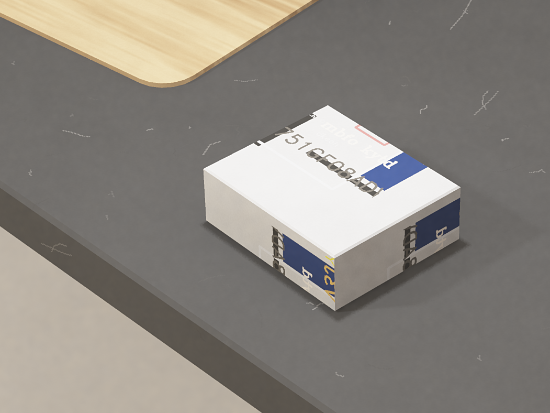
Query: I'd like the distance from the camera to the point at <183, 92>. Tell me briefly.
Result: It's about 977 millimeters away.
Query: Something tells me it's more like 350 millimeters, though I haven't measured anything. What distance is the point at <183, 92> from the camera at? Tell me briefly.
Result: Maybe 977 millimeters.
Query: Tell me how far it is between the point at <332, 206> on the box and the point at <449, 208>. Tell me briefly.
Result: About 50 millimeters.
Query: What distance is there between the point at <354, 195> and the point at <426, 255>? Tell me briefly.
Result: I get 40 millimeters.
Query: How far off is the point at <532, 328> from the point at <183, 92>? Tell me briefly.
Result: My estimate is 228 millimeters.
